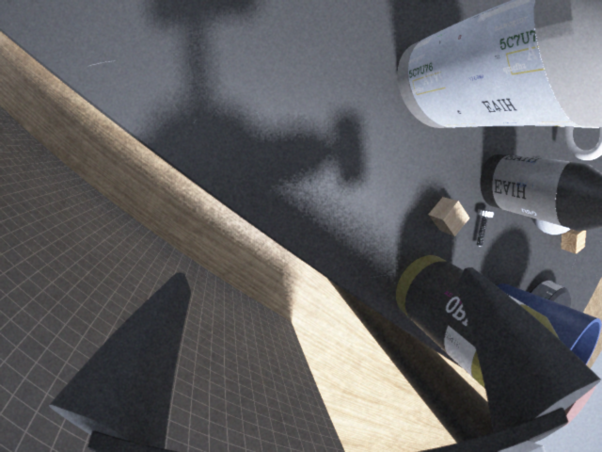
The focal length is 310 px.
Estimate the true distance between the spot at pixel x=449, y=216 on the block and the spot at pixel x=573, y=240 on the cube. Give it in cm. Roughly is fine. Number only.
22
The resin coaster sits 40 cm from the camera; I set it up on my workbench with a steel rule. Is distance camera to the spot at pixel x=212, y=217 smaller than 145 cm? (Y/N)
Y
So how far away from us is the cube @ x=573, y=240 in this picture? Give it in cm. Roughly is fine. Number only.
26
